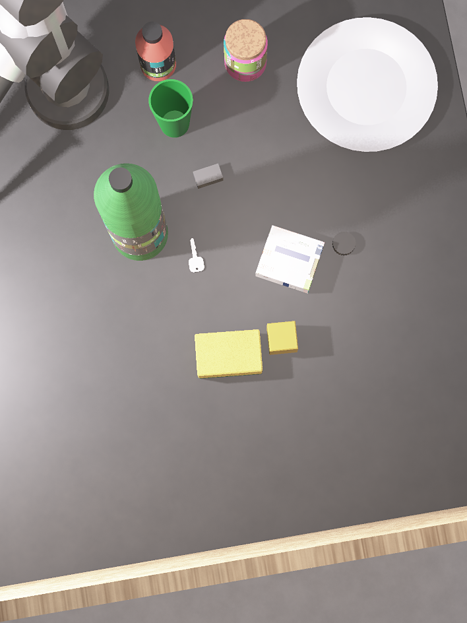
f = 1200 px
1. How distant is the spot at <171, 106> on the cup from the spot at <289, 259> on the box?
Approximately 0.31 m
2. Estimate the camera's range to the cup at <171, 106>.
Approximately 1.9 m
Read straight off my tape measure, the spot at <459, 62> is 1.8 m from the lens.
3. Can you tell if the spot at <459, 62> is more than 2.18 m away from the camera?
No
